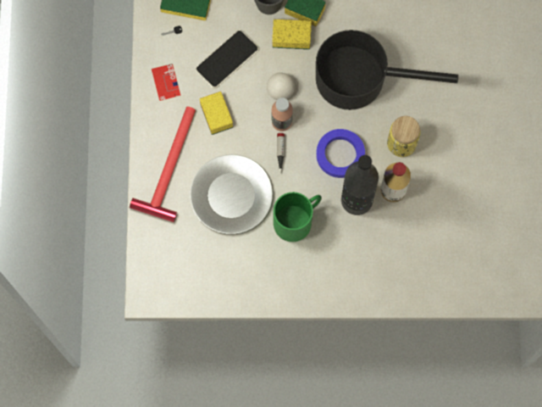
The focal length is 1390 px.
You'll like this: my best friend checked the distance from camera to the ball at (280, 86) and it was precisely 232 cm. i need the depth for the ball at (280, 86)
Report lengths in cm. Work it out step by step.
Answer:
Depth = 232.0 cm, as given
No estimate is needed, so the answer is 232.0 cm.
